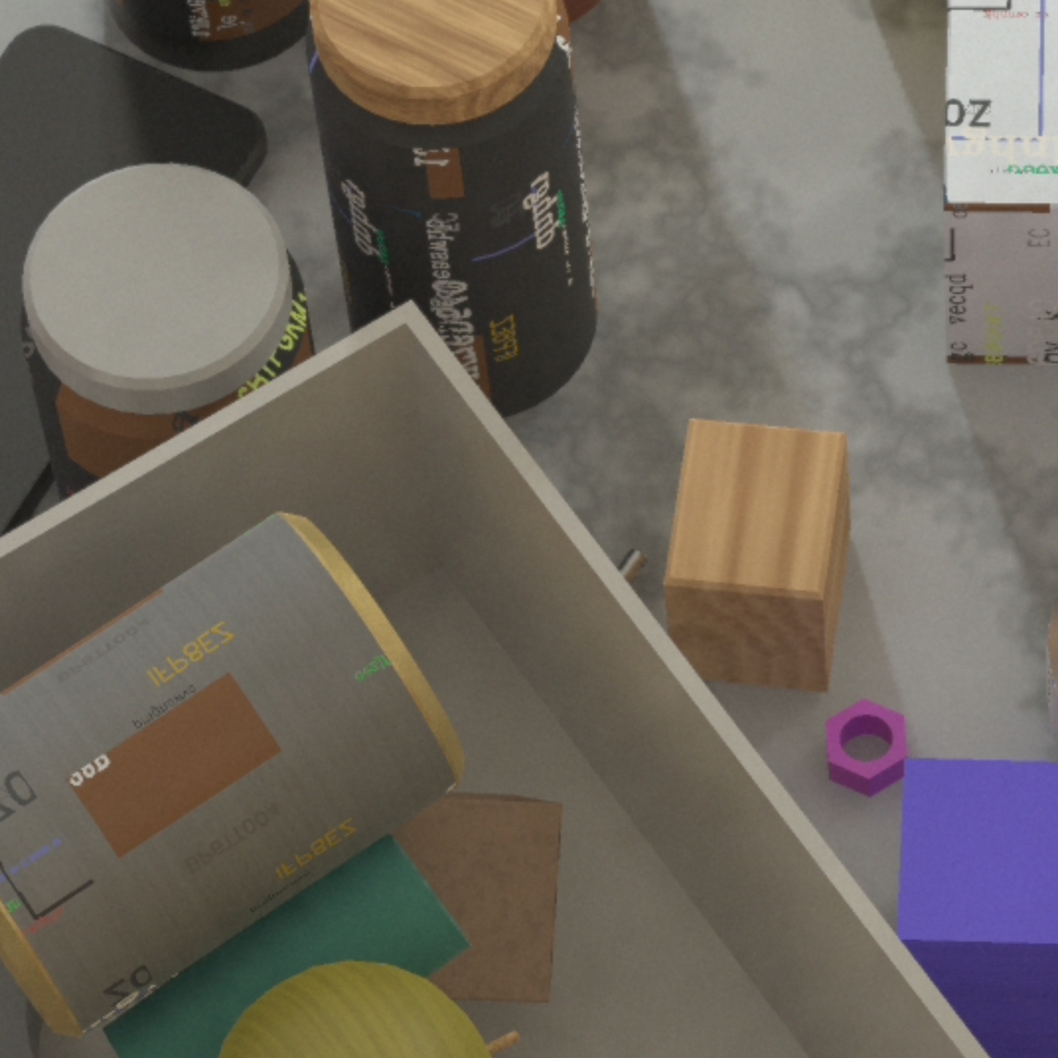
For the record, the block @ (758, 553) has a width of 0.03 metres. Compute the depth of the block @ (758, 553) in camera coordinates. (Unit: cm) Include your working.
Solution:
True span = 3.0 cm (as stated)
Edge pixels: (669, 546), (844, 563)
Span in pixels = sqrt((844 - 669)**2 + (563 - 546)**2) = 176 px
Focal length ~ 7080 px
Distance = focal length * true span / span in pixels = 7080 * 3.0 / 176 = 120.7 cm
